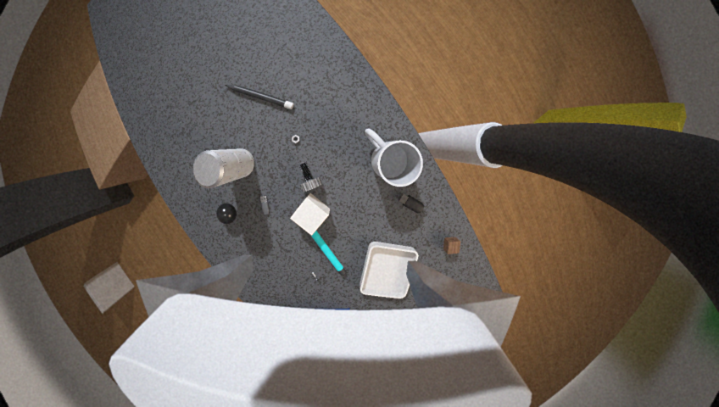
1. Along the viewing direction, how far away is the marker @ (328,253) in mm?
465mm
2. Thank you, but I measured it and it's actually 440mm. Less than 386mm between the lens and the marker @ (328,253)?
no
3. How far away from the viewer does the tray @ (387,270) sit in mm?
465mm
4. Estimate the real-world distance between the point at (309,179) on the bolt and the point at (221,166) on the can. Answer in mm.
146mm
